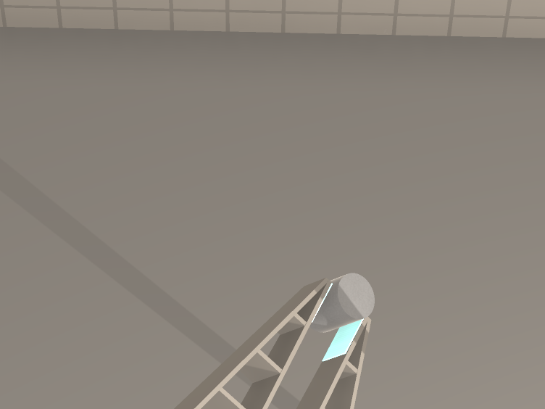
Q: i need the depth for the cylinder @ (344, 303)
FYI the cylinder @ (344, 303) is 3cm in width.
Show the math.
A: True size = 3.0 cm (from the question)
Opposite edges: (319, 309), (372, 290)
Size in the image = √((372 − 319)² + (309 − 290)²) = 56 px
Focal length ≈ 2280 px
Depth = focal length × true size ÷ size in the image = 2280 × 3.0 ÷ 56 = 122.1 cm
